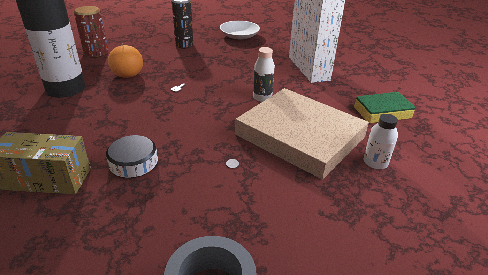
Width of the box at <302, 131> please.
20.8 cm

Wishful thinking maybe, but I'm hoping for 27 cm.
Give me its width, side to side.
20.8 cm

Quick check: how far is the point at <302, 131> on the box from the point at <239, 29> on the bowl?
61.7 cm

